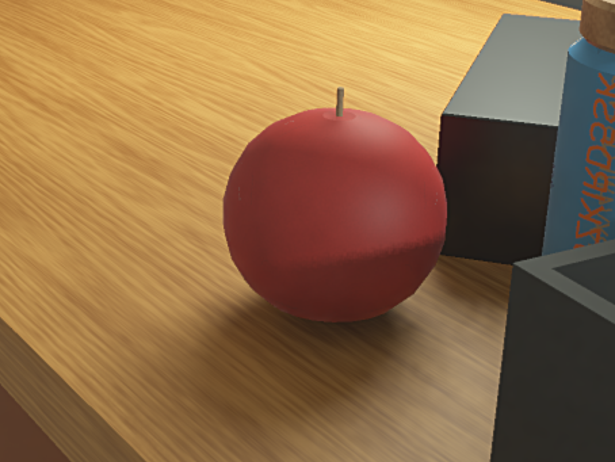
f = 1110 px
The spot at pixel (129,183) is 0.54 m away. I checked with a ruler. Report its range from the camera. Seen from the camera, the spot at pixel (129,183) lies at a depth of 0.54 m.
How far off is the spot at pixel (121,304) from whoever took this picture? The distance between the lens and the spot at pixel (121,304) is 0.424 m.
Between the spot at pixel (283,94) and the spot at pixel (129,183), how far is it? As the crow flies, the spot at pixel (129,183) to the spot at pixel (283,94) is 0.176 m.
